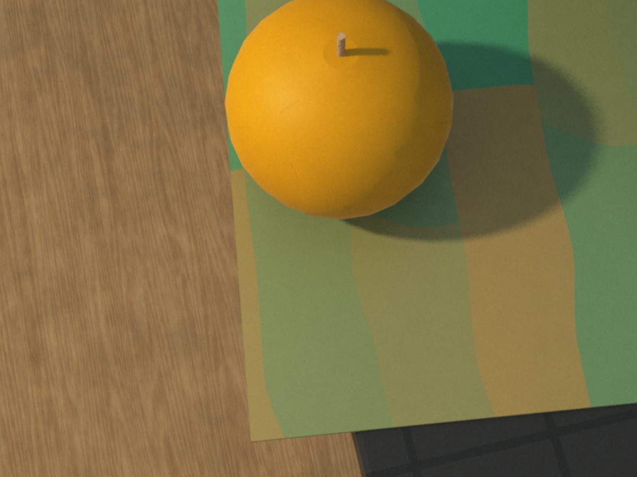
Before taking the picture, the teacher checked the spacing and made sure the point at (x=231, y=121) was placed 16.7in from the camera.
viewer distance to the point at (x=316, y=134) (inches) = 15.6
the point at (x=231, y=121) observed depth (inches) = 16.7
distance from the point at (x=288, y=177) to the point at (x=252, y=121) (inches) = 1.1
